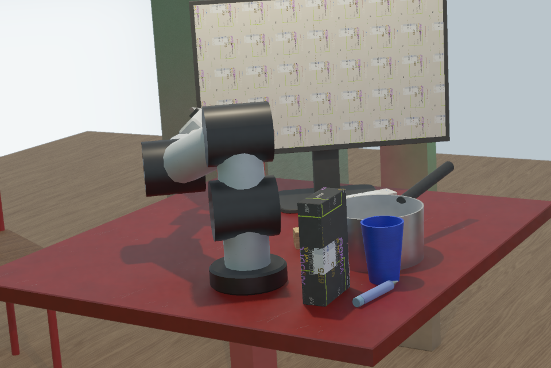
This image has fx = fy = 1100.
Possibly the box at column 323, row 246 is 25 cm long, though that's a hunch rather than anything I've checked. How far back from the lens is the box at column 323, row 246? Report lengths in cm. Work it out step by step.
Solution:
Physical span ~ 18.6 cm
Endpoints: (321, 189), (326, 305)
Span in pixels = sqrt((326 - 321)**2 + (305 - 189)**2) = 116 px
Distance = focal length * physical span / span in pixels = 1100 * 18.6 / 116 = 176.4 cm
